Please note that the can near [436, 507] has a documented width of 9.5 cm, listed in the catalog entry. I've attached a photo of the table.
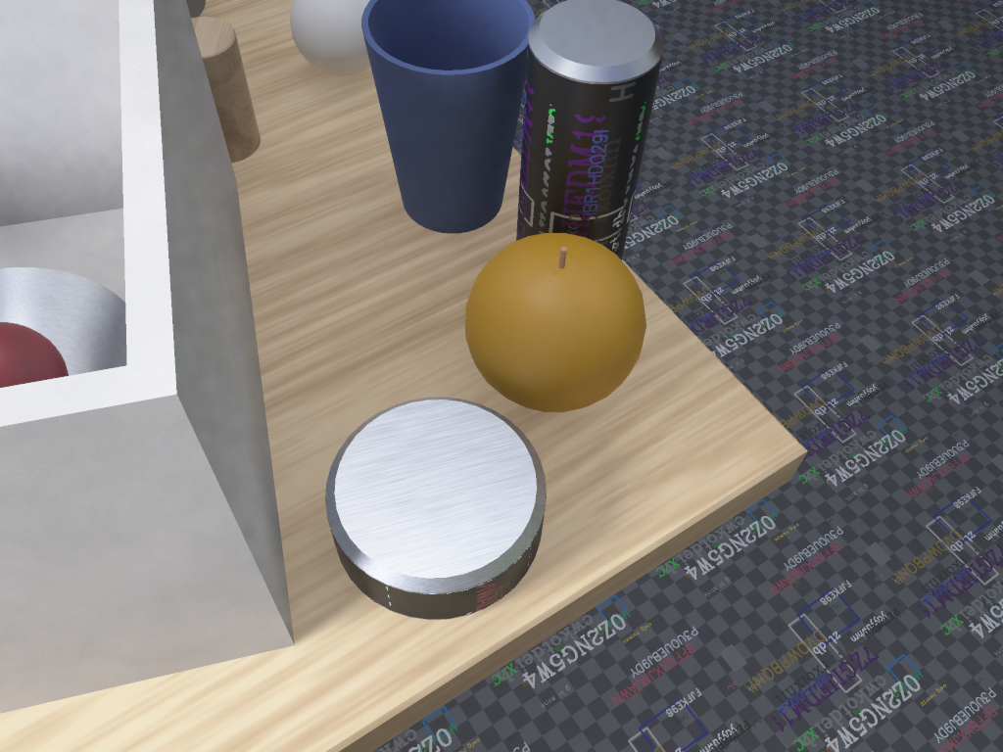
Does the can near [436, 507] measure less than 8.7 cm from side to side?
No.
